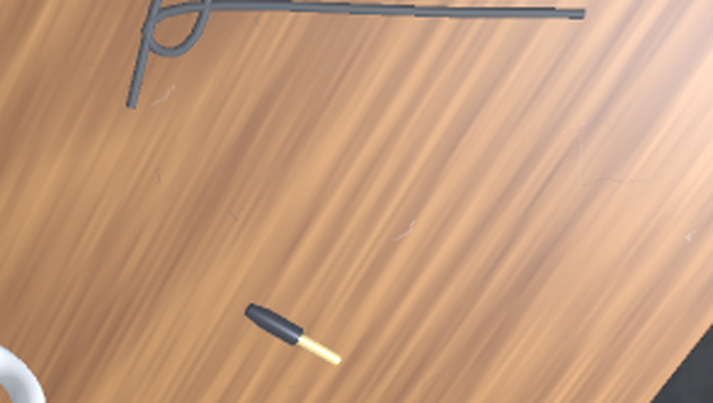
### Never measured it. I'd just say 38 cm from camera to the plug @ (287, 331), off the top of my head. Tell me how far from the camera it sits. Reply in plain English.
The camera is 34.9 cm from the plug @ (287, 331).

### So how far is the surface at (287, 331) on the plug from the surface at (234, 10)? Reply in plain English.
About 10.9 cm, straight-line.

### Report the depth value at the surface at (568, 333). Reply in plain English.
Around 37.5 cm.

